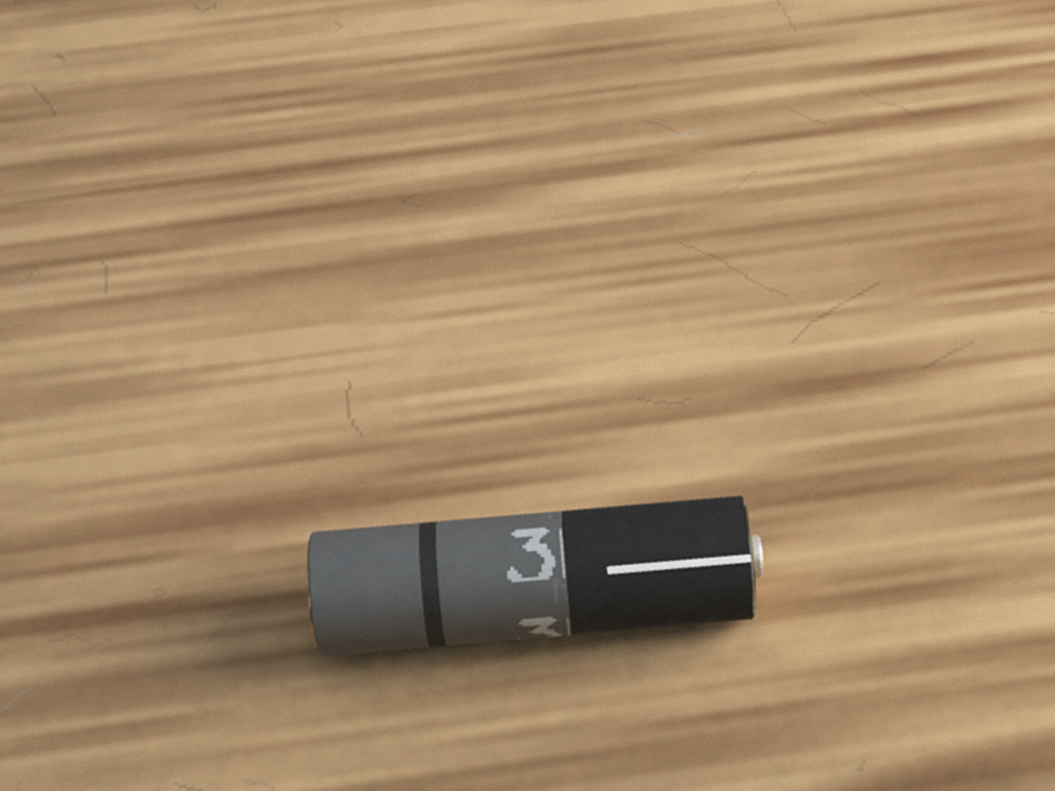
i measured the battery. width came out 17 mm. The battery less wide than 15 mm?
no
